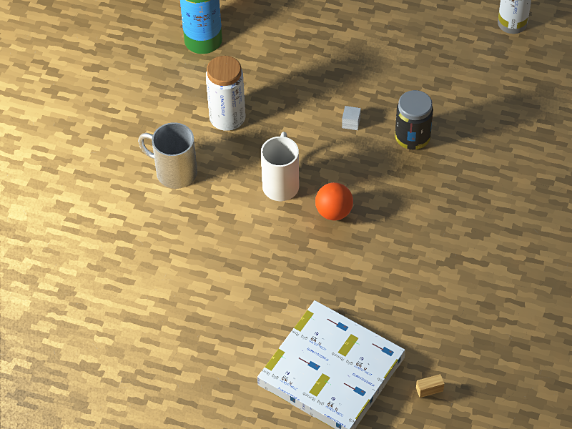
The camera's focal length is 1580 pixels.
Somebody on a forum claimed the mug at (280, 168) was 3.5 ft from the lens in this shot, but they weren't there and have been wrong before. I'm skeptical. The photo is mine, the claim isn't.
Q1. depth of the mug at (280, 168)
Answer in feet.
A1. 9.4

